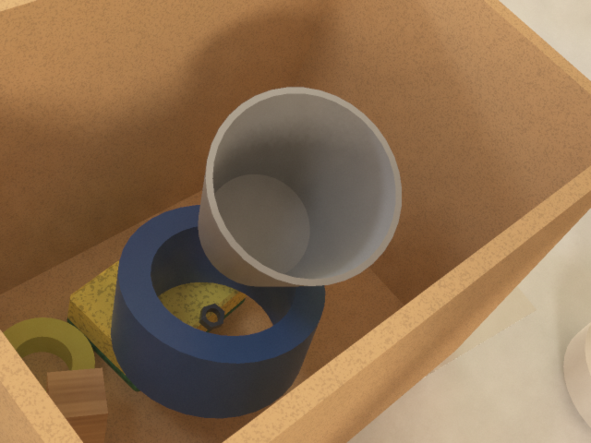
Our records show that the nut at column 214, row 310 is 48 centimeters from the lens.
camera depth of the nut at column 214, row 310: 48 centimeters.
